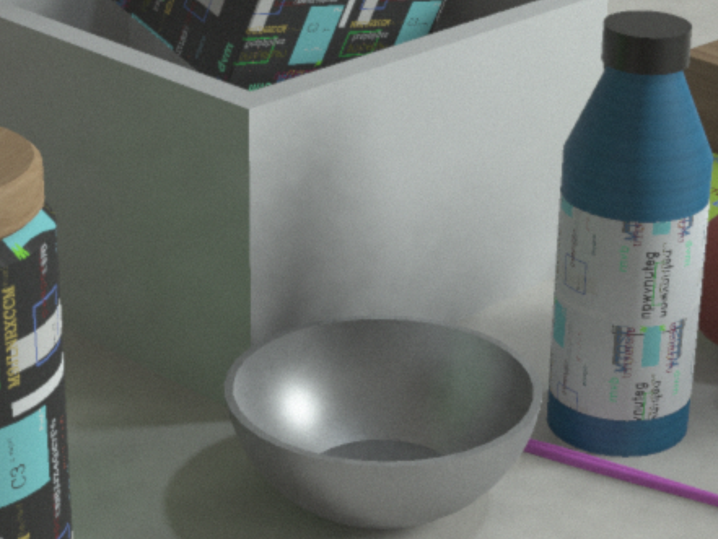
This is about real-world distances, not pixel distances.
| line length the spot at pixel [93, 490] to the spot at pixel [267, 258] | 4 in |
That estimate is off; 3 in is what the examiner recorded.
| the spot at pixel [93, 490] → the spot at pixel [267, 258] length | 3 in |
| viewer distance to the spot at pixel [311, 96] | 21 in |
